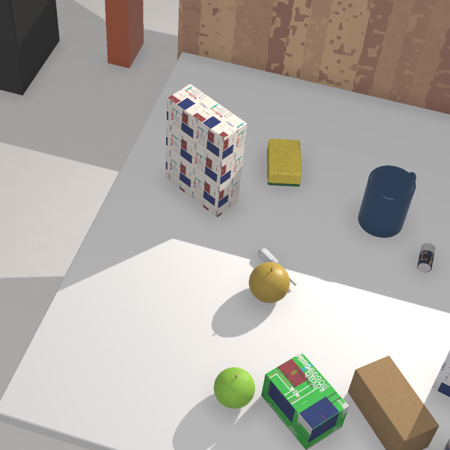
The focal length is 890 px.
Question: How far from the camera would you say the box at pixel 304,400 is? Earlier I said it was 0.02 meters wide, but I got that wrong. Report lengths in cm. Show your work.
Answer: Physical span ~ 13.2 cm
Opposite edges: (277, 367), (331, 432)
Span in pixels = sqrt((331 - 277)**2 + (432 - 367)**2) = 85 px
Depth = focal length * physical span / span in pixels = 890 * 13.2 / 85 = 138.2 cm
